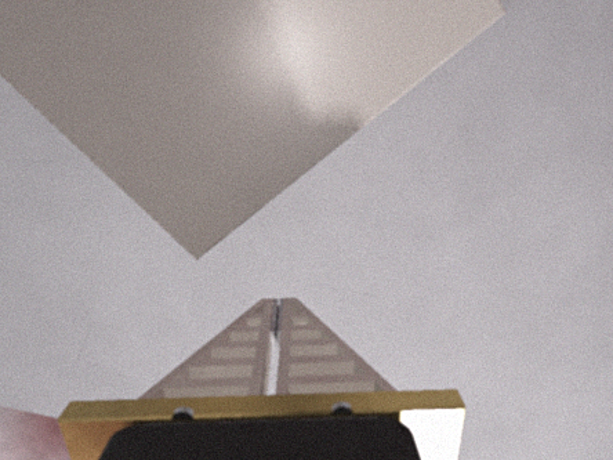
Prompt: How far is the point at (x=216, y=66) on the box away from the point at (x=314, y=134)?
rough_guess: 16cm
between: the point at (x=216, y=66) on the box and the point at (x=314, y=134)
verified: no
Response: From the point at (x=216, y=66) on the box to the point at (x=314, y=134) it is 3.1cm.

